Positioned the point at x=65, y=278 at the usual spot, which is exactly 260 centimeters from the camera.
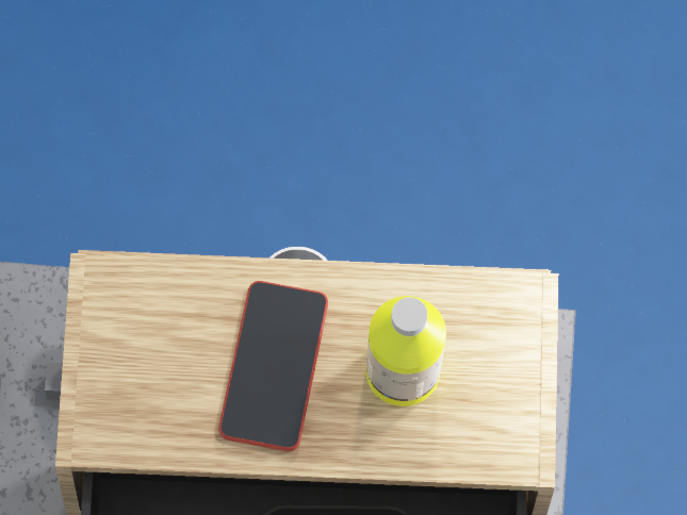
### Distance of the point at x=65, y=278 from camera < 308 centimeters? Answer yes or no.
Yes.

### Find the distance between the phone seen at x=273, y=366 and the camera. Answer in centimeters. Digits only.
211

